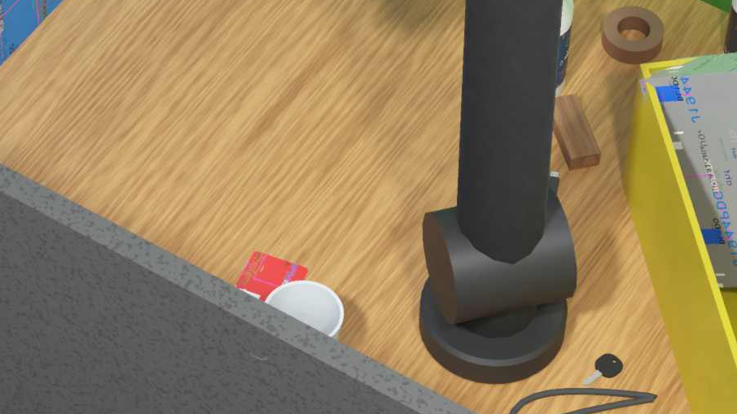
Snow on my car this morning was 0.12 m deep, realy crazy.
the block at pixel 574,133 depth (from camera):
2.76 m.
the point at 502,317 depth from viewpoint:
2.57 m.
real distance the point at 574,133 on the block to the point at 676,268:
0.23 m.
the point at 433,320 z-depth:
2.6 m.
